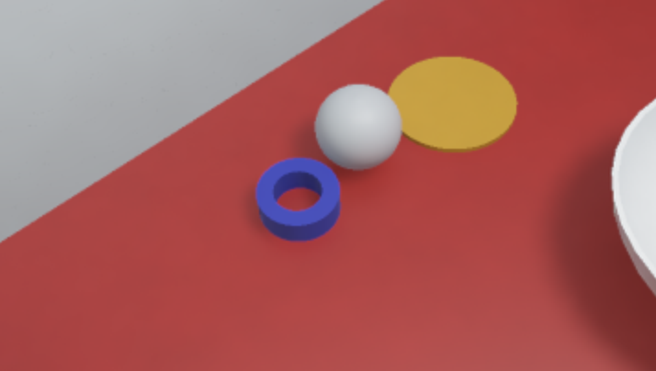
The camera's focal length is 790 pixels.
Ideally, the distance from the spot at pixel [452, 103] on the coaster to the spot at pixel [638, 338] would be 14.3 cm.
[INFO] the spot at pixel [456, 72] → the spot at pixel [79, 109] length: 40.4 cm
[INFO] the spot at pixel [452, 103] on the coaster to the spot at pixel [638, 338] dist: 19.5 cm
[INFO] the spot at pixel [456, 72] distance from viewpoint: 59.6 cm
